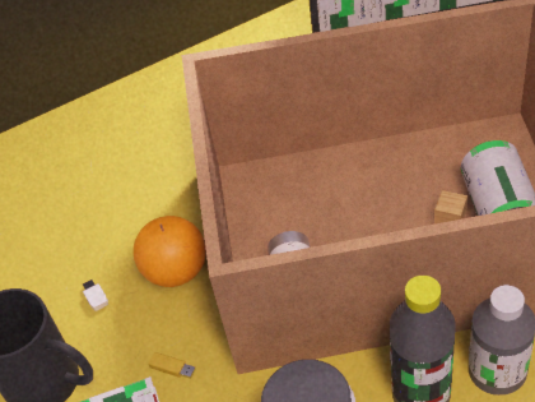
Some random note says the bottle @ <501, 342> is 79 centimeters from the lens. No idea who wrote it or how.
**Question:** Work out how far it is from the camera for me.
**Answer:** 86.3 centimeters

